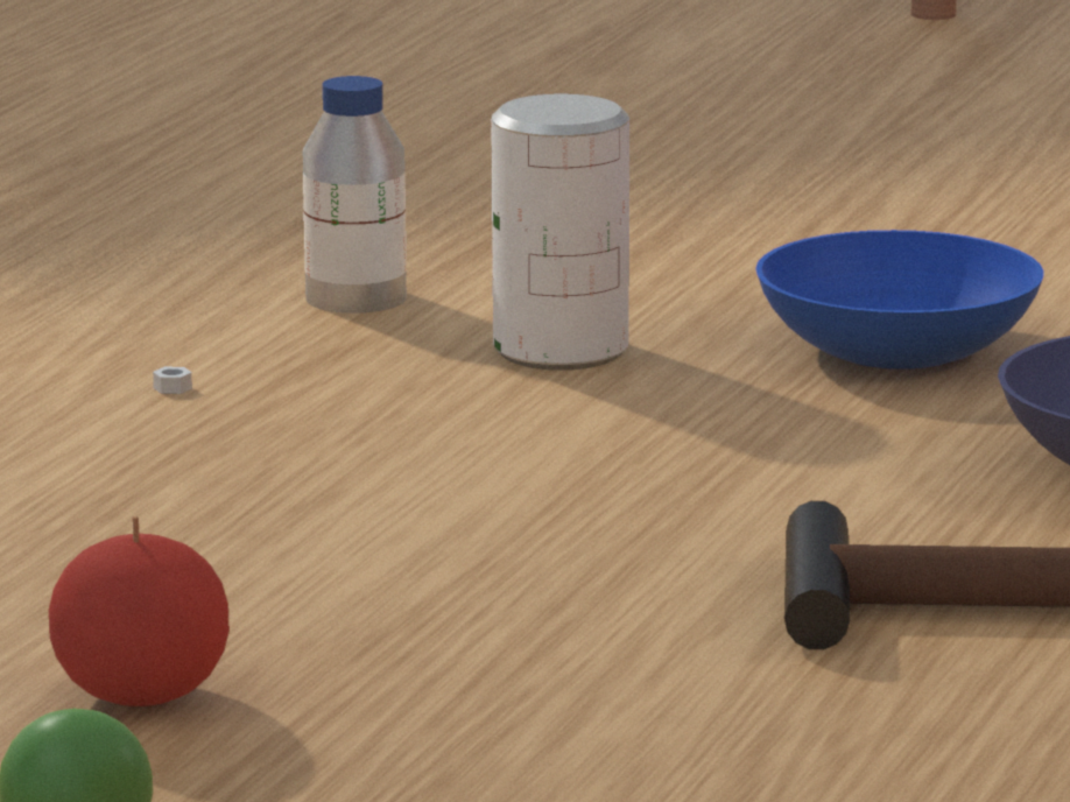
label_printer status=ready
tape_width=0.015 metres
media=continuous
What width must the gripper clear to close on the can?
about 0.07 metres
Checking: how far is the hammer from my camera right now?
about 2.04 metres
